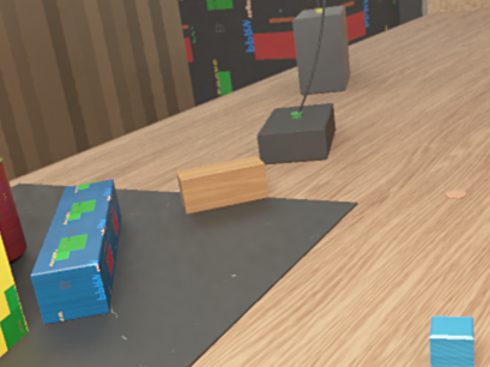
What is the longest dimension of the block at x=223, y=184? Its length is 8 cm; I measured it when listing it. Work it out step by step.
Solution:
Actual size = 8.0 cm, as given
There's nothing to calculate: the length is 8.0 cm.
